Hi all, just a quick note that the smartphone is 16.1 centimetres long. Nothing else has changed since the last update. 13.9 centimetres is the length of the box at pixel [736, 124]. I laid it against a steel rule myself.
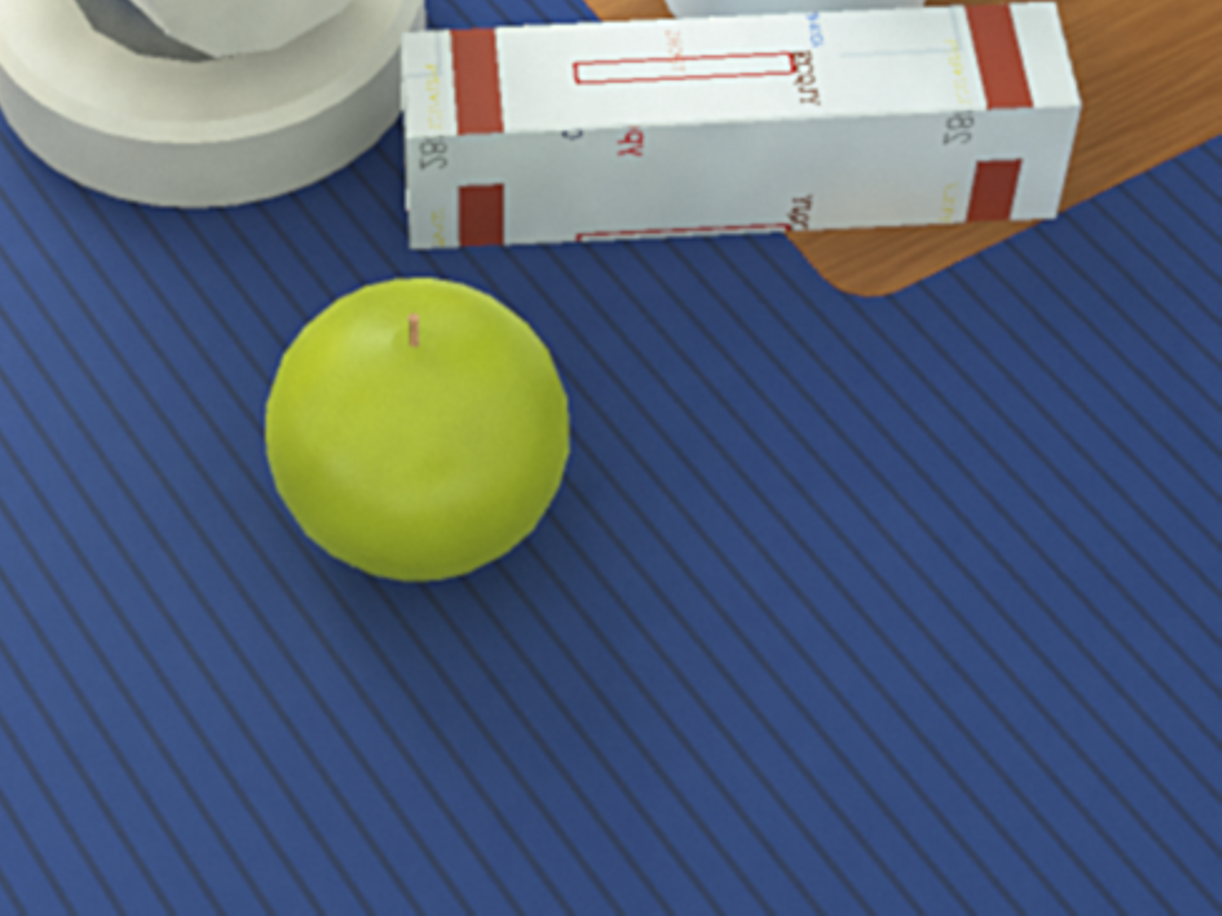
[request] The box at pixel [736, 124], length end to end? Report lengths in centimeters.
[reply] The span of the box at pixel [736, 124] along its longest direction is 13.9 centimetres.
